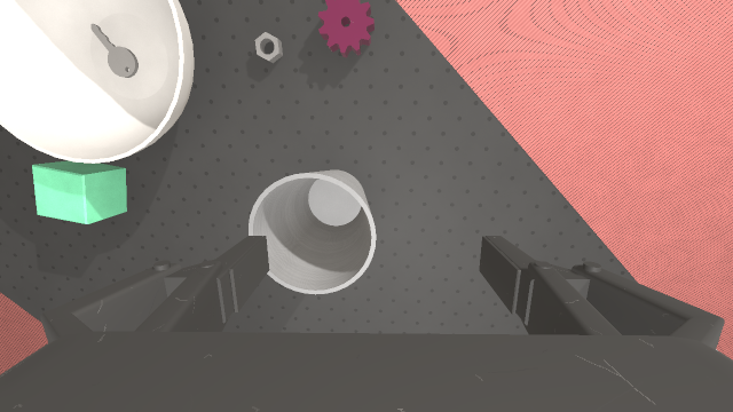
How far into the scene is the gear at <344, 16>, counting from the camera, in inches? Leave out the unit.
9.3
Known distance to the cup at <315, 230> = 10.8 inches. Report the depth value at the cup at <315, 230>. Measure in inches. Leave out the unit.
10.8
